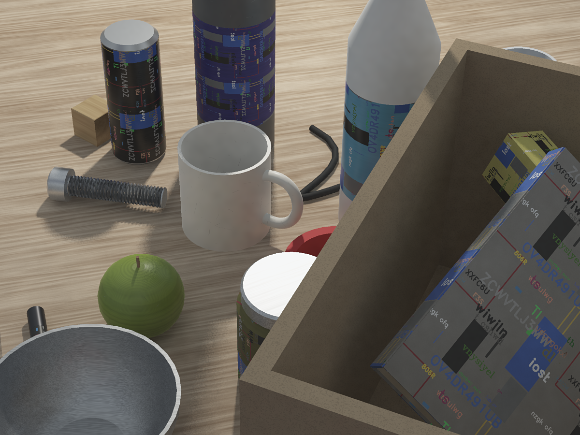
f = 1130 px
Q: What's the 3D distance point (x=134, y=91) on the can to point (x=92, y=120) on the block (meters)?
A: 0.082
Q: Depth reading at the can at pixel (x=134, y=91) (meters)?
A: 1.036
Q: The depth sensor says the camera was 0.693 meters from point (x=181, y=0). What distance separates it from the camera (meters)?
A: 0.693
